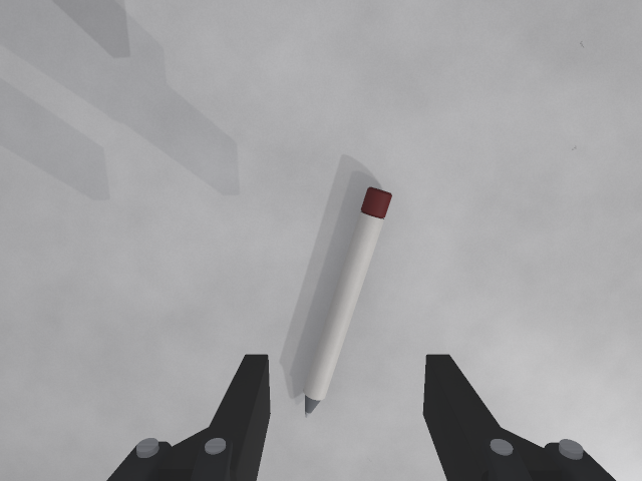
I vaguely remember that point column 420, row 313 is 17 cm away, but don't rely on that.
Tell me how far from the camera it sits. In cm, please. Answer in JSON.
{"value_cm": 23}
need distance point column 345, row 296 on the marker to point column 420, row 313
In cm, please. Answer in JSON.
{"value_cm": 4.8}
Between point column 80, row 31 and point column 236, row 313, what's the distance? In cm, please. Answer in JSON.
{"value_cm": 15.9}
